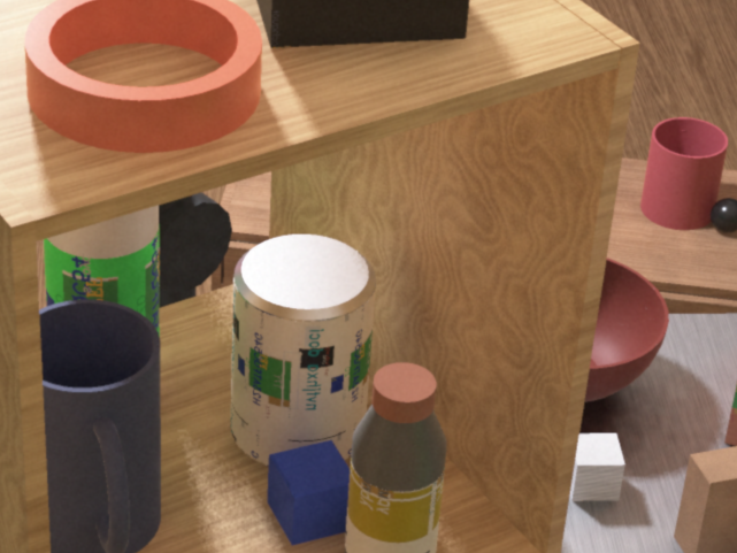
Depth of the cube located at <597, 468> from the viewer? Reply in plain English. The cube located at <597, 468> sits about 1.566 m away.
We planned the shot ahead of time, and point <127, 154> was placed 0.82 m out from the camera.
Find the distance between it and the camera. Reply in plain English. Using the given value, 0.82 m.
